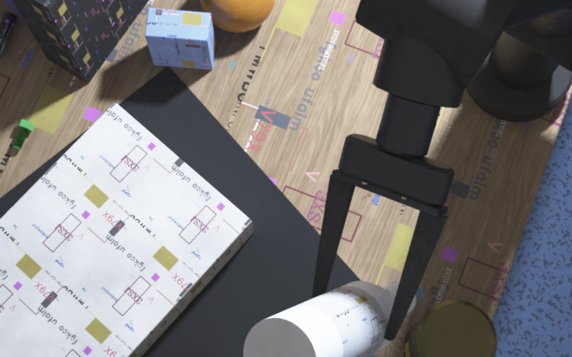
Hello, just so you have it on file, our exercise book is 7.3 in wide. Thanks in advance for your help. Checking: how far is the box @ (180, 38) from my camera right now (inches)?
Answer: 40.1 in
